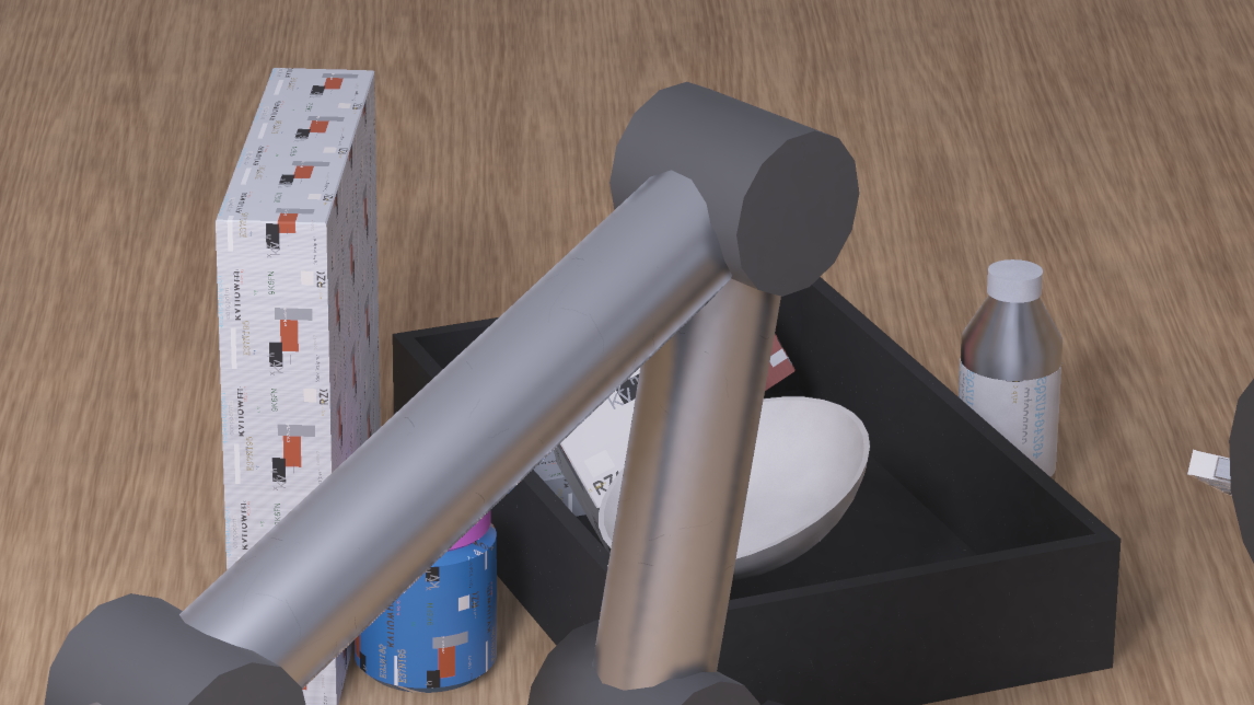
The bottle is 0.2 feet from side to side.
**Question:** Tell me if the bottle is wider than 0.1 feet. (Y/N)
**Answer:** Y

